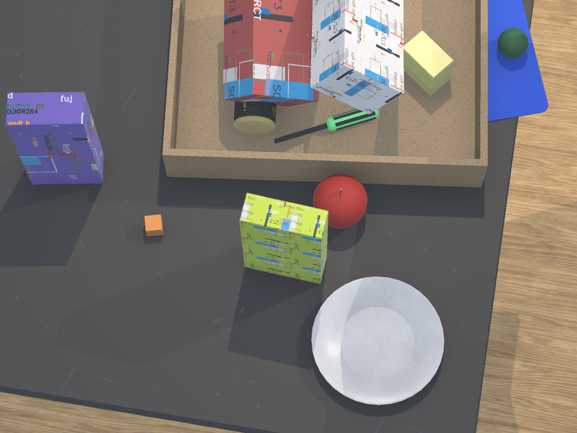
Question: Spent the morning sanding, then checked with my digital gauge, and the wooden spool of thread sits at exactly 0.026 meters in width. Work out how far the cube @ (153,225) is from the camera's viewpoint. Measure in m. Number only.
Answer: 2.1

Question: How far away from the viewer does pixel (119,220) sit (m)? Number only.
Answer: 2.1

